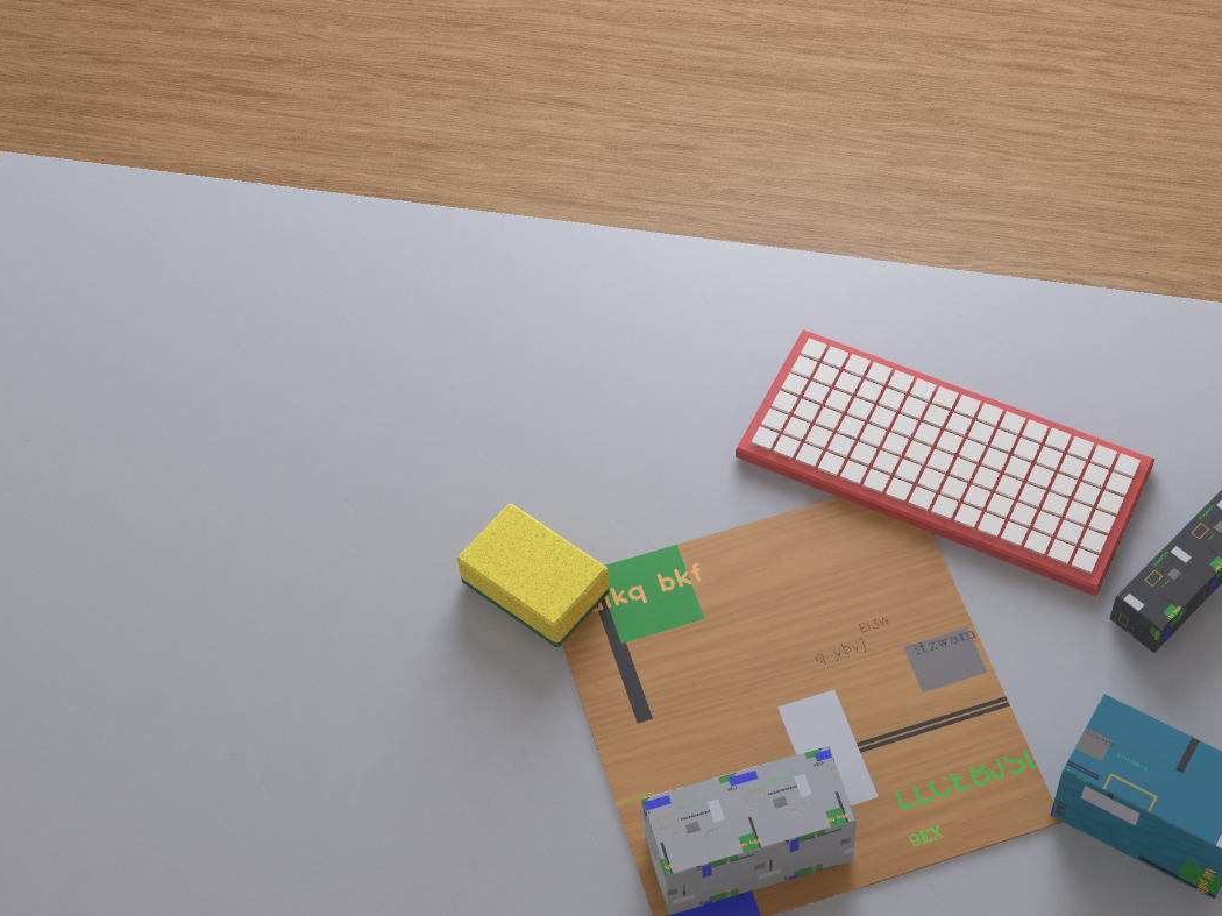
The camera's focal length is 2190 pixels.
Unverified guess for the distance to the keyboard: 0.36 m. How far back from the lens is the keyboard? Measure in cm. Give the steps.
Real span ≈ 29.9 cm
Opposite edges: (770, 390), (1126, 528)
Span in pixels = √((1126 − 770)² + (528 − 390)²) = 382 px
Depth = focal length × real span ÷ span in pixels = 2190 × 29.9 ÷ 382 = 171.4 cm
